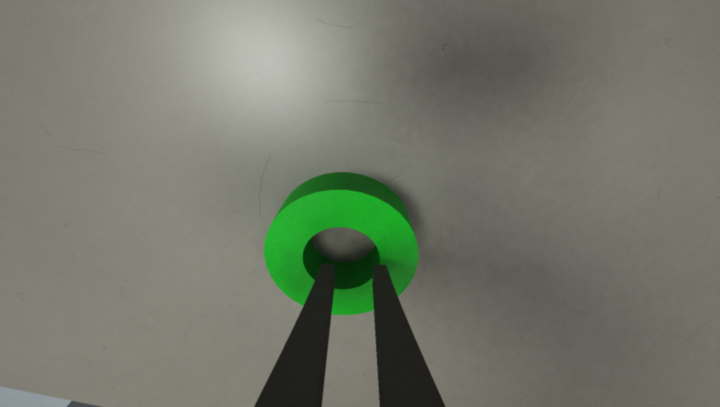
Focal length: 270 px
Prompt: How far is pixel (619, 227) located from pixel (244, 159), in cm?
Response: About 17 cm apart.

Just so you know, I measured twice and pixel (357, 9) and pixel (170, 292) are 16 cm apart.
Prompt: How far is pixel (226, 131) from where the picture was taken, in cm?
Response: 11 cm.

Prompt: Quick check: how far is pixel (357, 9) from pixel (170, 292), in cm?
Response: The stated value is 16 cm.

